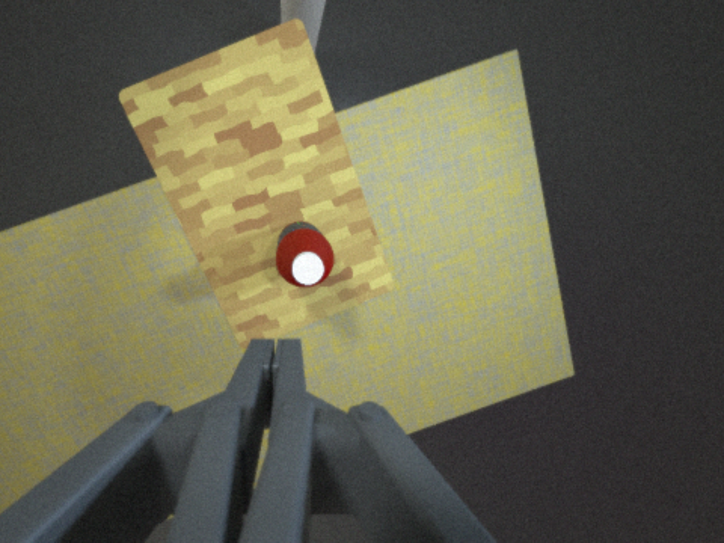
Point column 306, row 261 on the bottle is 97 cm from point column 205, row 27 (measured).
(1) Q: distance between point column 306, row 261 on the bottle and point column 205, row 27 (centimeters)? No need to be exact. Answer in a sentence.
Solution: It's 97 cm.
